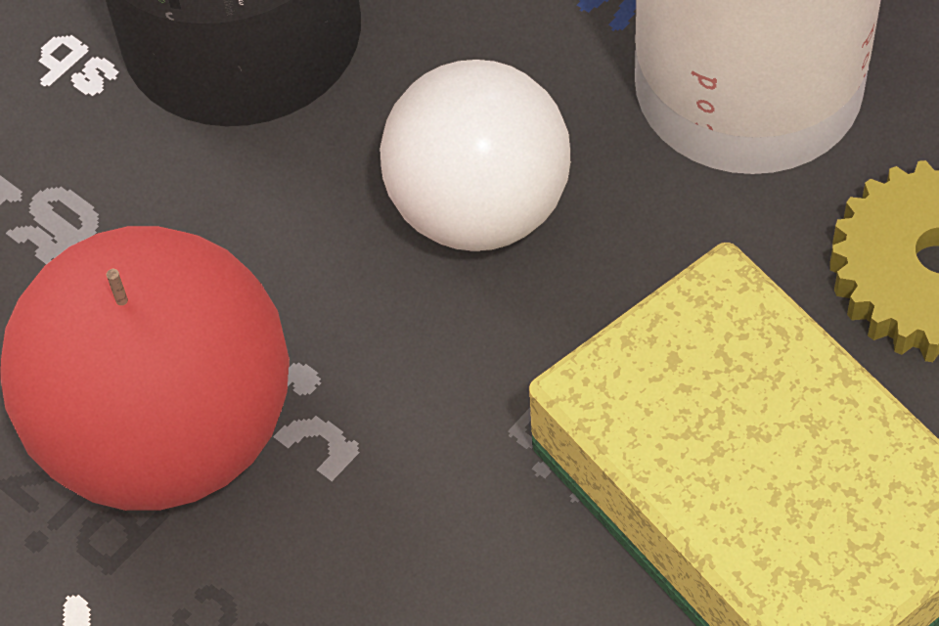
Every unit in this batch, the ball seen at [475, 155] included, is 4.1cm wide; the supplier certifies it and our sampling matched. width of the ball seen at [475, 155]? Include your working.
Actual size = 4.1 cm (your figure)
Answer: 4.1 cm
